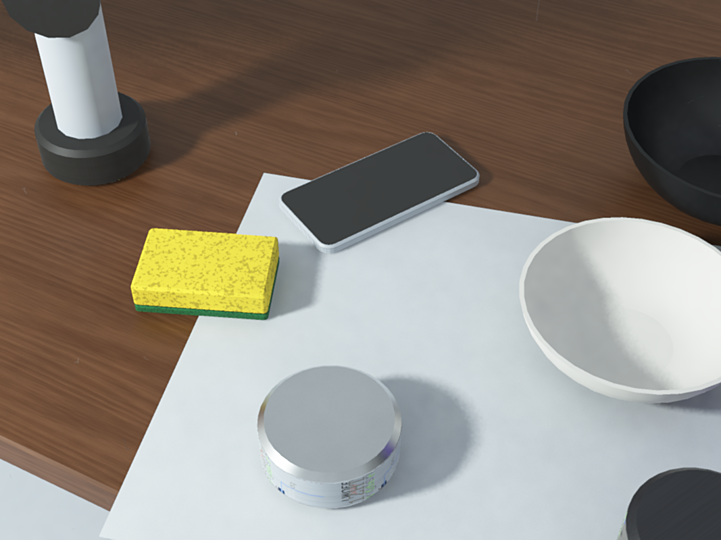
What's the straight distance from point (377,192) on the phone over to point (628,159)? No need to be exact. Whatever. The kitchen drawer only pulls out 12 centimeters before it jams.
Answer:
21 centimeters.
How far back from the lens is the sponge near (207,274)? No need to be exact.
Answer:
72 centimeters.
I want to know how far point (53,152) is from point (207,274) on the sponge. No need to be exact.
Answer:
17 centimeters.
